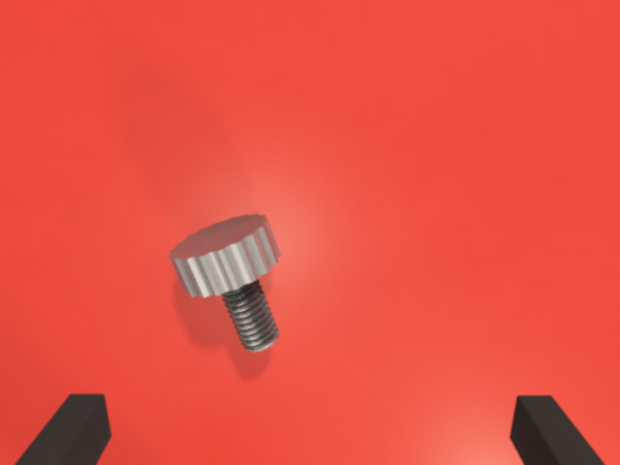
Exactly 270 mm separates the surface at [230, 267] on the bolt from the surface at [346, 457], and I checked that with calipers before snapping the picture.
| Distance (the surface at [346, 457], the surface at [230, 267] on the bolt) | 270 mm |
